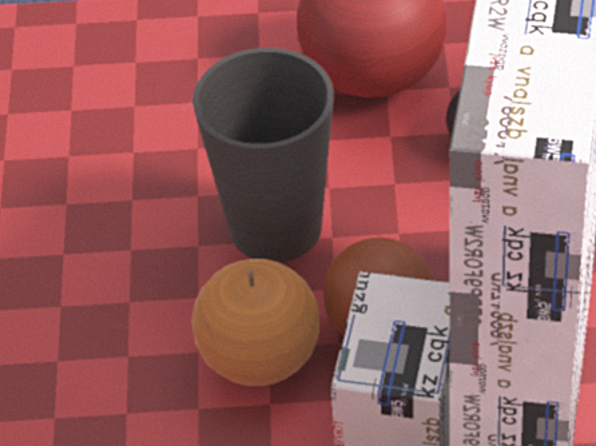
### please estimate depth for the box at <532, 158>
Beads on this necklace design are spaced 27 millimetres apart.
Around 740 millimetres

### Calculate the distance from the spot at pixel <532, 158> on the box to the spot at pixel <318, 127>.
Around 291 millimetres

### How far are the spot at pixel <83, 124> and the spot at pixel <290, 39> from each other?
Around 132 millimetres

